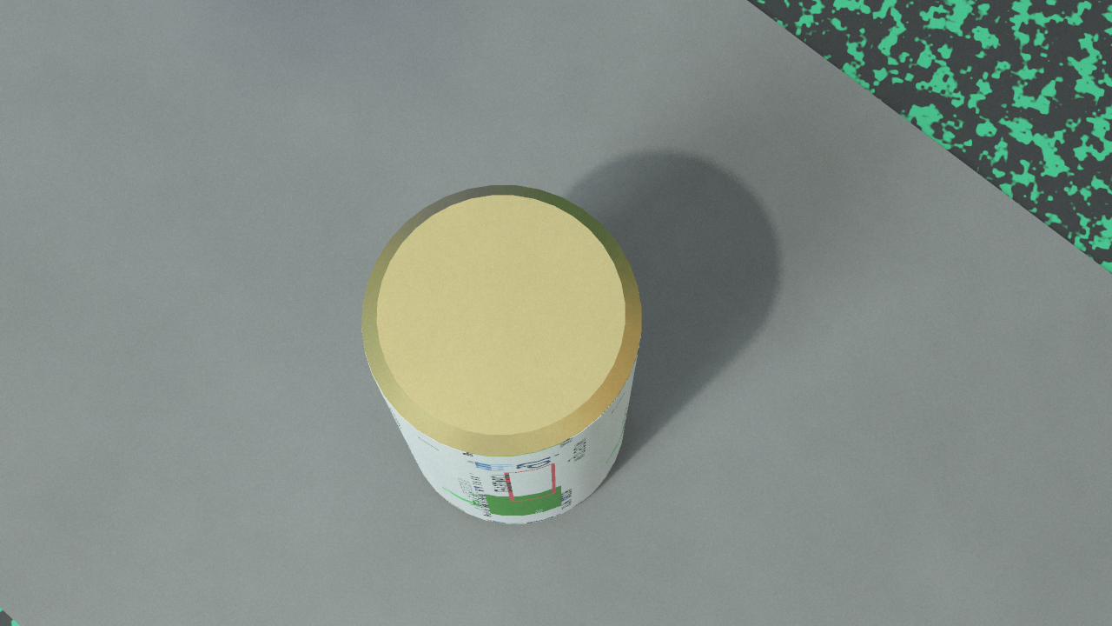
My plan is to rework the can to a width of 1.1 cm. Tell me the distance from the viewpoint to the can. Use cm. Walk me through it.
True span ~ 6.4 cm
Edges: (361, 327), (632, 376)
Span in pixels = sqrt((632 - 361)**2 + (376 - 327)**2) = 275 px
Focal length ~ 1610 px
Depth = focal length * true span / span in pixels = 1610 * 6.4 / 275 = 37.5 cm
